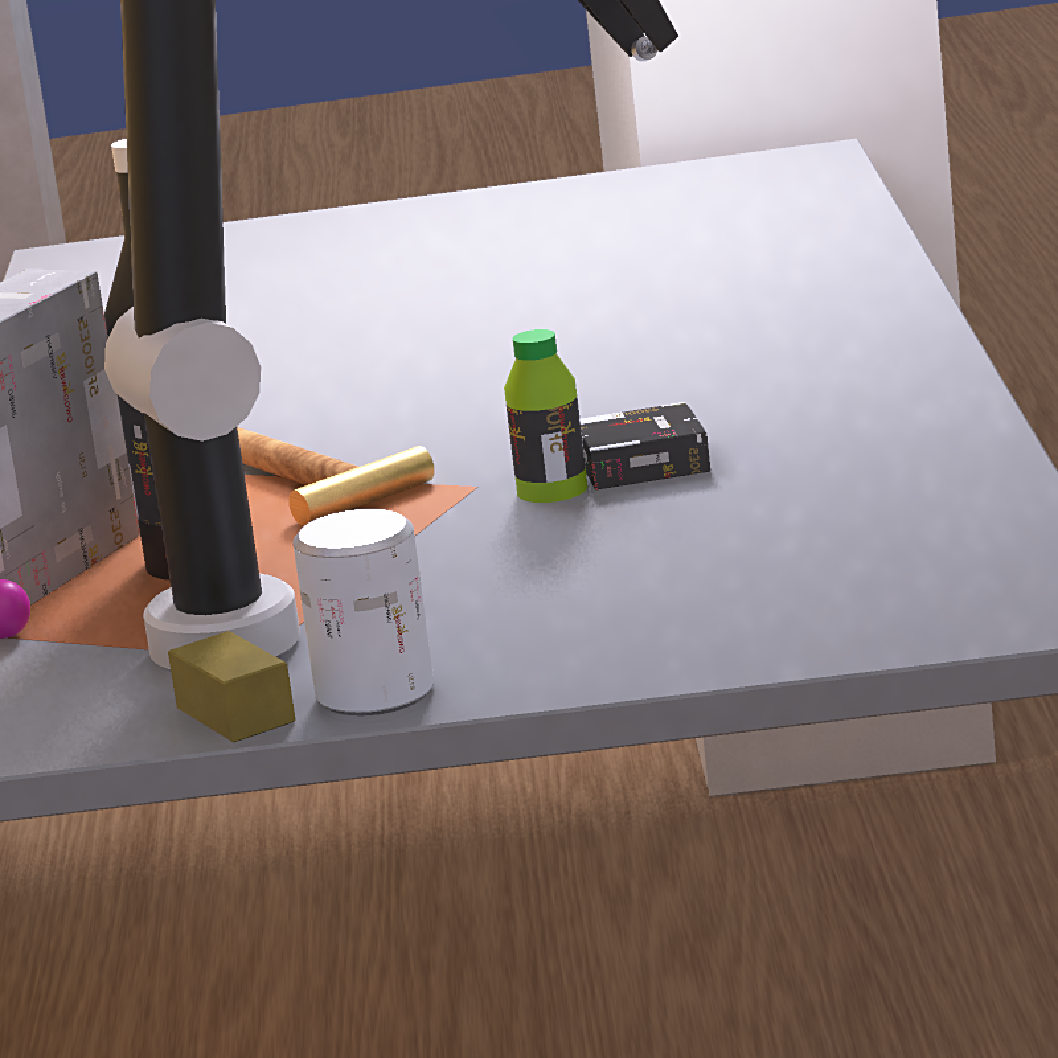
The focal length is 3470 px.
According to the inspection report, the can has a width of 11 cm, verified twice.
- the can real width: 11 cm.
